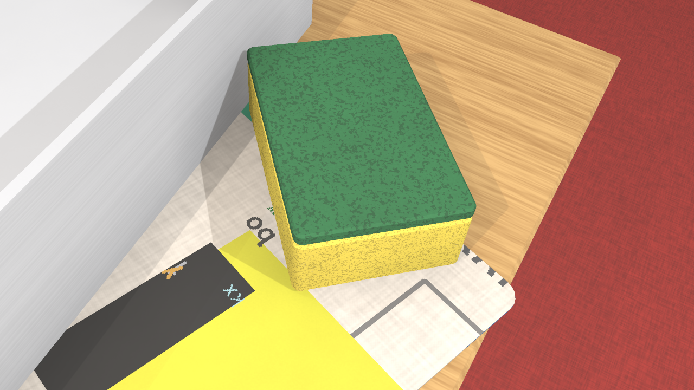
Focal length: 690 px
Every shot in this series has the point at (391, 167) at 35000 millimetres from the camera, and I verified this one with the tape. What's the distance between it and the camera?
I think there's been a mix-up: it looks like 272 millimetres, not 35000 millimetres.
